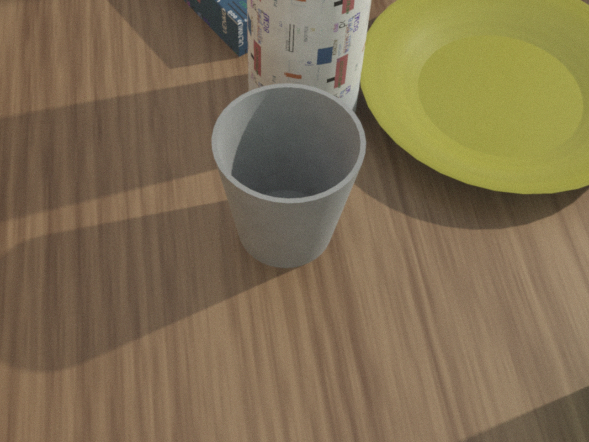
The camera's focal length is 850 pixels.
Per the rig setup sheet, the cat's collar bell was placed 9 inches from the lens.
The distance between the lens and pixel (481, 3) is 25.5 inches.
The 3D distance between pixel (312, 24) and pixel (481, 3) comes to 8.3 inches.
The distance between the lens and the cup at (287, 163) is 21.2 inches.
